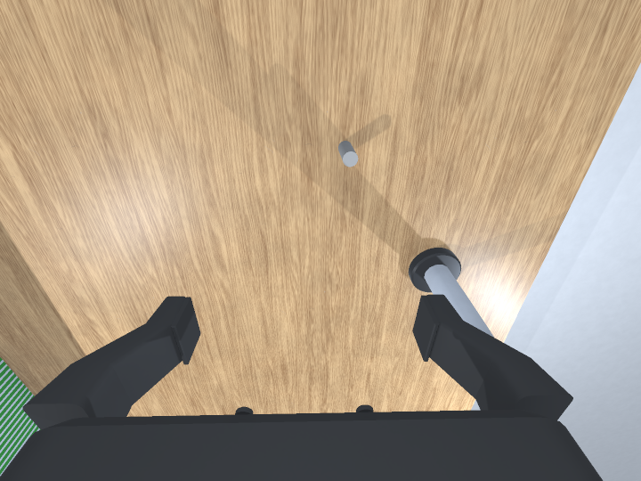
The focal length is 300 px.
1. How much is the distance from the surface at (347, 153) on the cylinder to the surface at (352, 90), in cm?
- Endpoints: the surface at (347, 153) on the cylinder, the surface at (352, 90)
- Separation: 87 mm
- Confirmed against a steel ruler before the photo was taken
8.7 centimetres.
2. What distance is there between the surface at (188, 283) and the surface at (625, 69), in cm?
72.2 centimetres.
